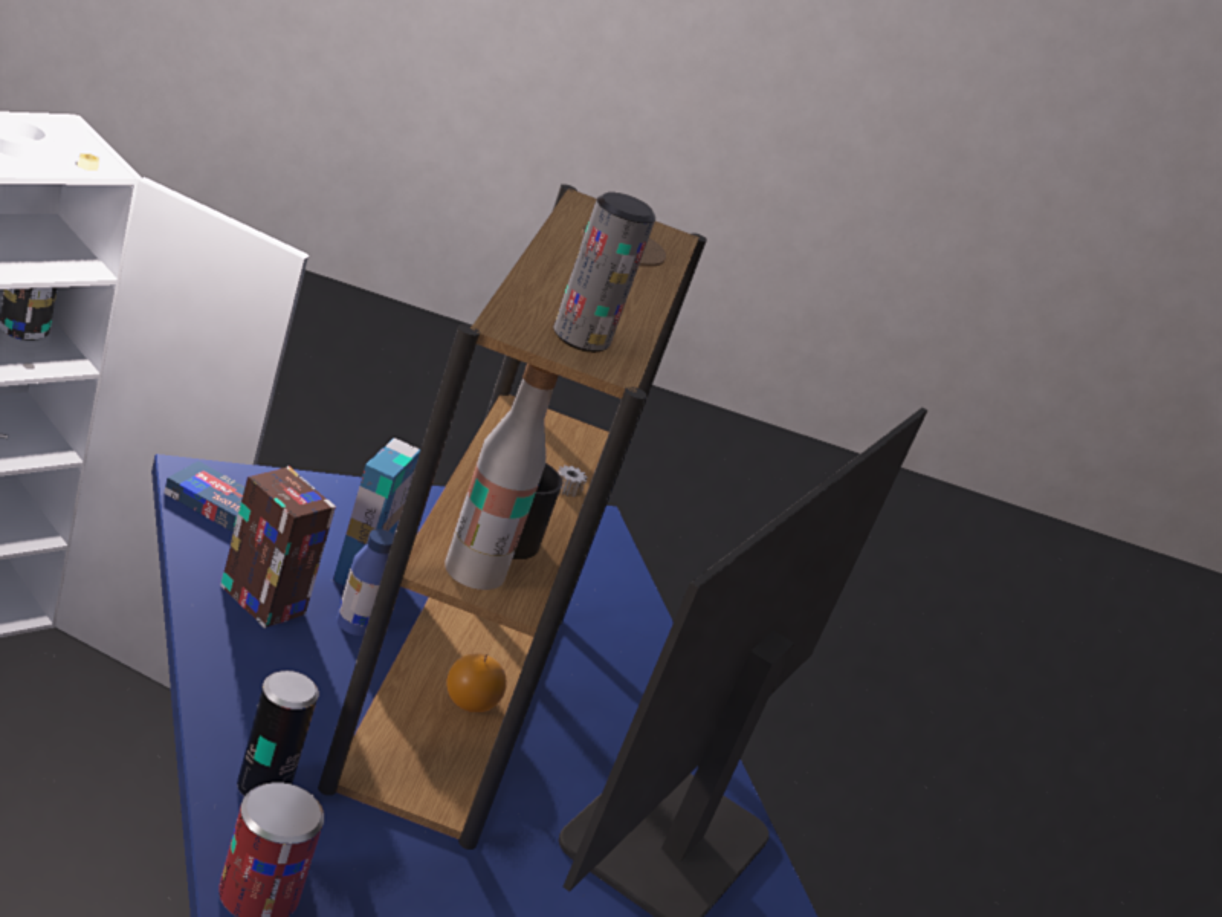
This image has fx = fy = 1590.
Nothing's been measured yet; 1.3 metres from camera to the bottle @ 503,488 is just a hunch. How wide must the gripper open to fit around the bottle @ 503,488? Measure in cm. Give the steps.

Distance from the camera ≈ 146.2 cm
Edge pixels: (477, 468), (536, 487)
Span in pixels = √((536 - 477)² + (487 - 468)²) = 62 px
True span = distance from the camera × span in pixels / focal length = 146.2 × 62 / 1590 = 5.7 cm
